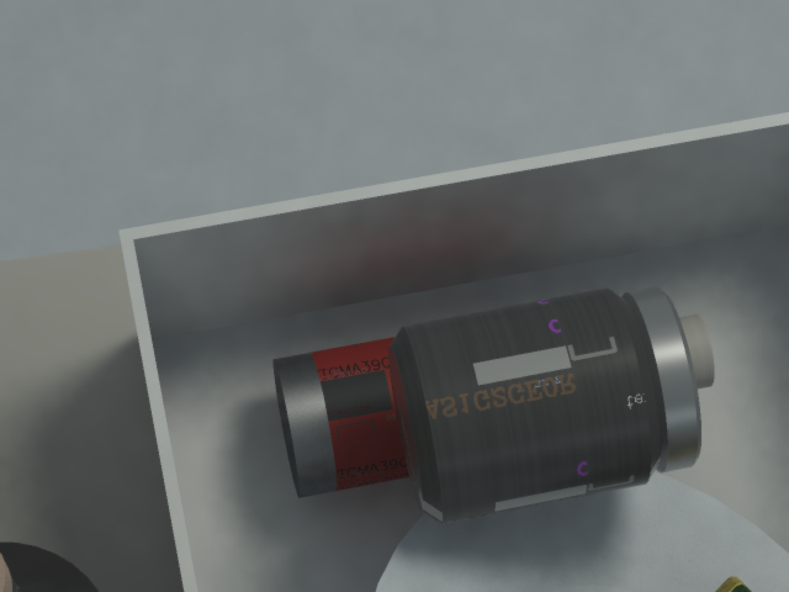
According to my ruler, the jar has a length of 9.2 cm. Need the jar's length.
9.2 cm.
